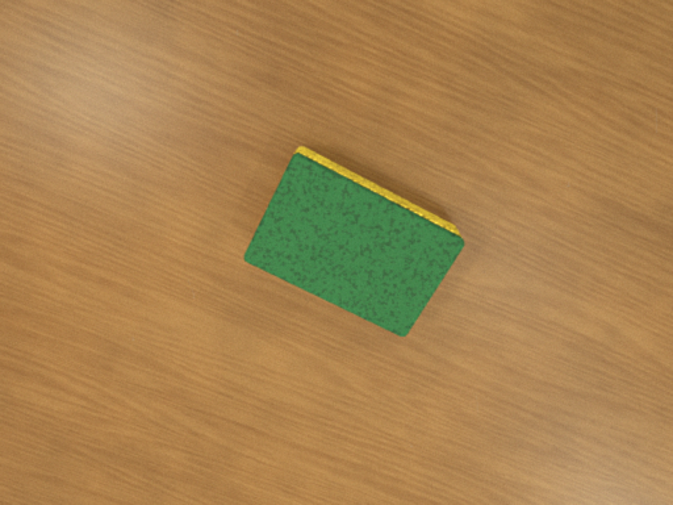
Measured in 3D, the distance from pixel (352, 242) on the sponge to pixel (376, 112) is 0.07m.
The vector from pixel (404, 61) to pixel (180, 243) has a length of 0.16m.
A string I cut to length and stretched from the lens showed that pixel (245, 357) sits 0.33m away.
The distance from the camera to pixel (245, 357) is 0.33m.
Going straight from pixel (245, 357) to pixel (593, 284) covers 0.21m.
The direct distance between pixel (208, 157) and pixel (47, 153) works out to 0.09m.
